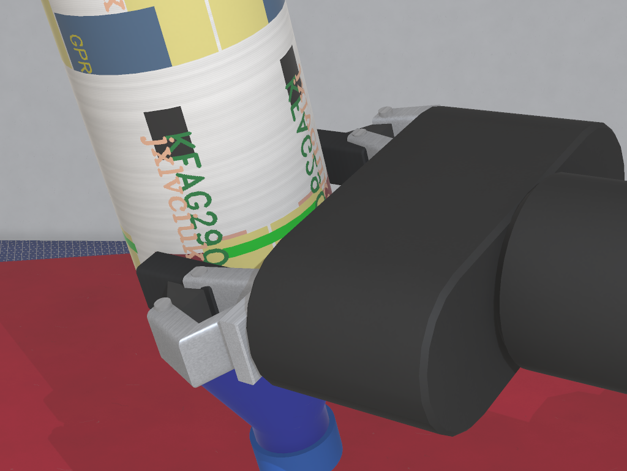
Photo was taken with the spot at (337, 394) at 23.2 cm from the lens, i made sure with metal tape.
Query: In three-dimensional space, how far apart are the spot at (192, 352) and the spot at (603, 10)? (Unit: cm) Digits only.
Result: 240.3
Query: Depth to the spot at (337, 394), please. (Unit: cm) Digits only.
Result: 23.2
